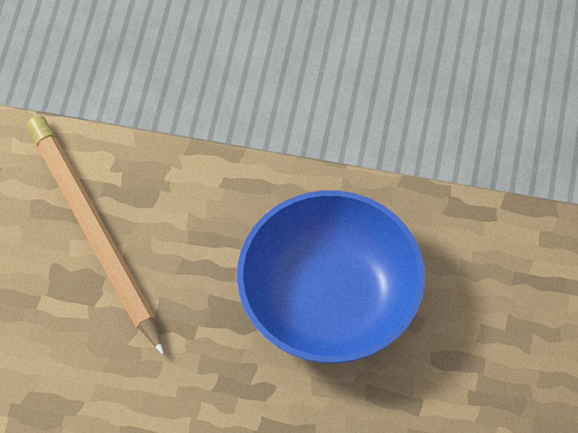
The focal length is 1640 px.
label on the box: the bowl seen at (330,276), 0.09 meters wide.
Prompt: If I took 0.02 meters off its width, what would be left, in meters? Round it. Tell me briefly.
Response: That comes to 0.07 meters.

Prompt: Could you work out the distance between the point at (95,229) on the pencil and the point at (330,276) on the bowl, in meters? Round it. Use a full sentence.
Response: The segment joining the point at (95,229) on the pencil and the point at (330,276) on the bowl has a length of 0.12 meters.

